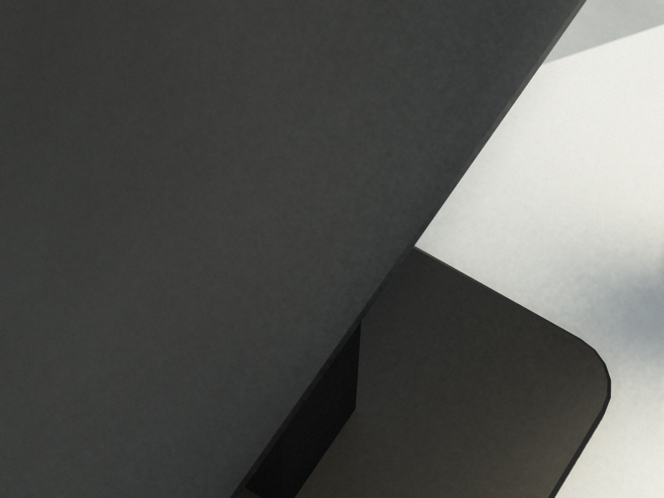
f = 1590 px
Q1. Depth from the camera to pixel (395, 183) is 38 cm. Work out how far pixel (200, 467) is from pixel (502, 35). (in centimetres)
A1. ~13.4 centimeters

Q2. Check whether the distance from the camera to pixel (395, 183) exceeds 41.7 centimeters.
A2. No

